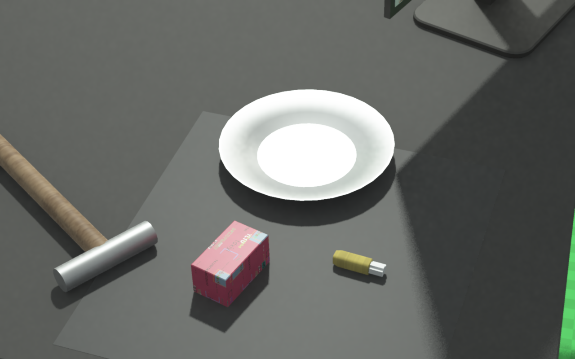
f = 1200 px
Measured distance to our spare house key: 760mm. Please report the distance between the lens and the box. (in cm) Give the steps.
True size ≈ 5.5 cm
Opposite edges: (210, 244), (251, 281)
Size in the image = √((251 − 210)² + (281 − 244)²) = 55 px
Distance = focal length × true size / size in the image = 1200 × 5.5 / 55 = 120.0 cm
